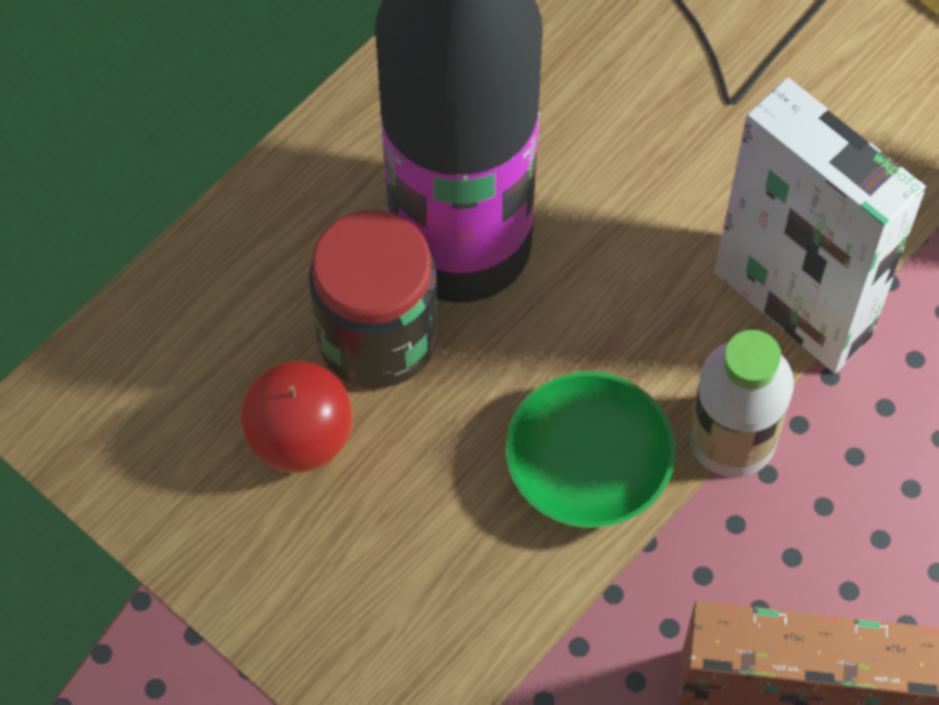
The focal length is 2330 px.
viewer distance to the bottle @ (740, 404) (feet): 4
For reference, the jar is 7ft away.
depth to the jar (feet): 7
